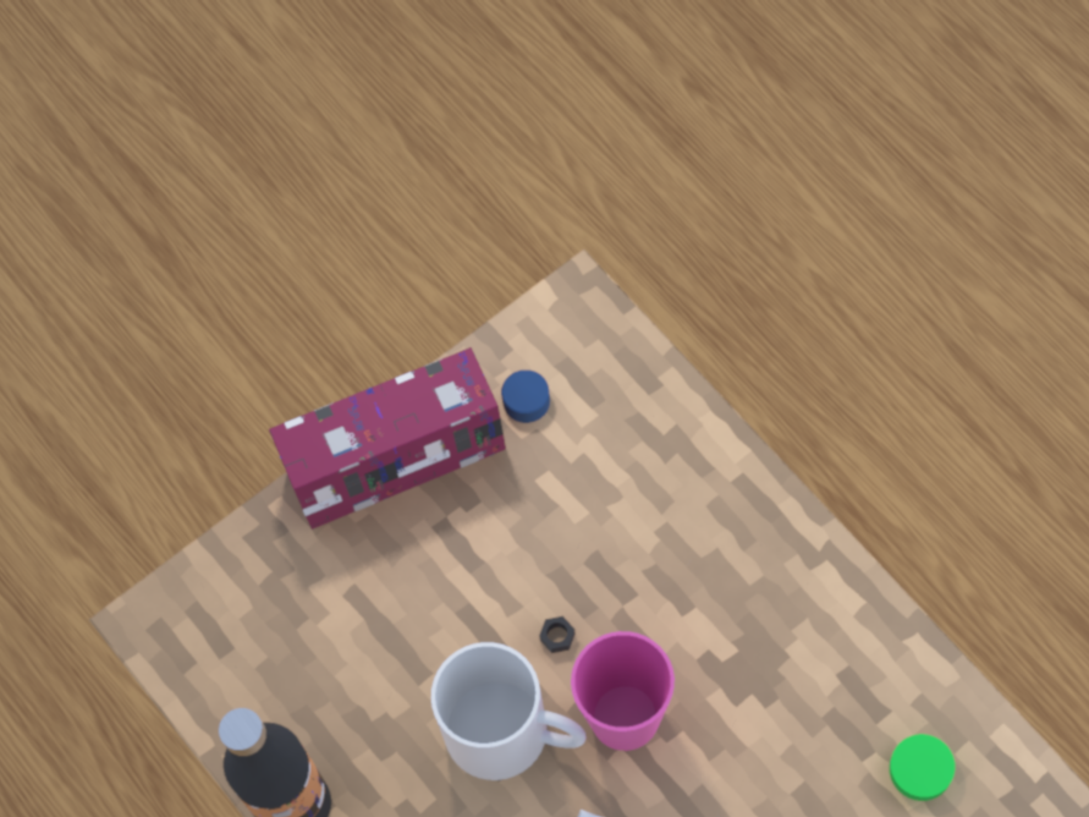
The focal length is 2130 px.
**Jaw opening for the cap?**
about 0.05 metres

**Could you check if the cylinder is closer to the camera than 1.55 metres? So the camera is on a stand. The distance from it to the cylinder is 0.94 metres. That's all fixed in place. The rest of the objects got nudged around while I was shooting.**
yes

